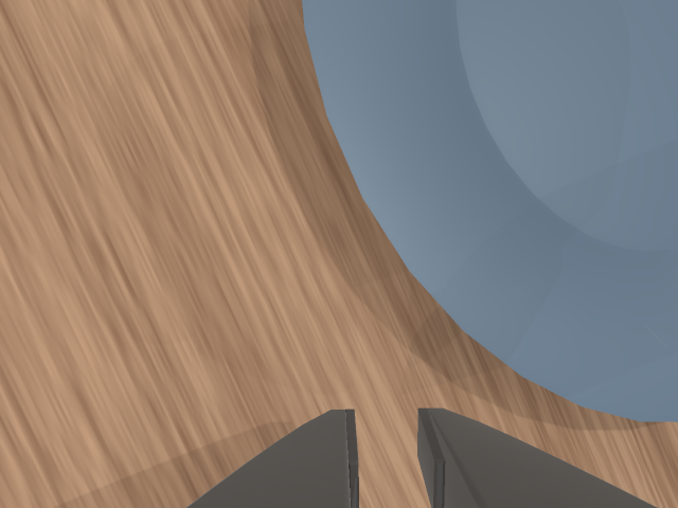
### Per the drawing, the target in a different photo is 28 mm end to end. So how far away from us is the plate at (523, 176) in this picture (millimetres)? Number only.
154

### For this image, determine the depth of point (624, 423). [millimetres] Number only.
163

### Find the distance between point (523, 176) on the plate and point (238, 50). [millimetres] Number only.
81

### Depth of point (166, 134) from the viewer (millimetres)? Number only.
125

